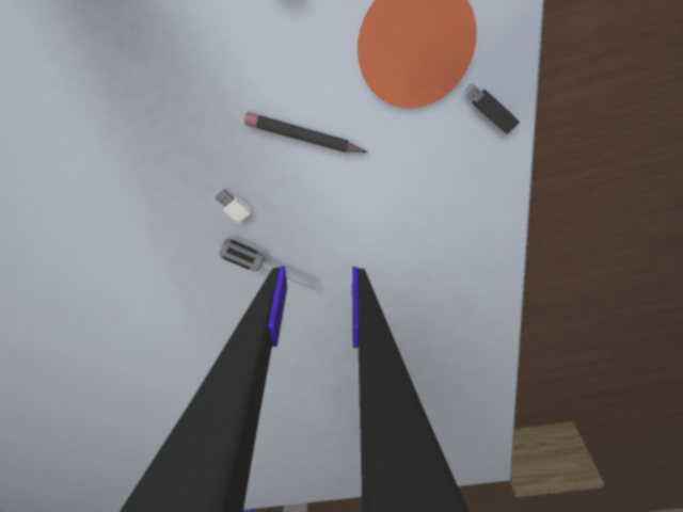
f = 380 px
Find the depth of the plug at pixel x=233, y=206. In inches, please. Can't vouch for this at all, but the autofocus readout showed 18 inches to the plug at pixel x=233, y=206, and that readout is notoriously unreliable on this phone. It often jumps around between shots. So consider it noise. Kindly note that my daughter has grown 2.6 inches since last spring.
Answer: ~13.8 inches
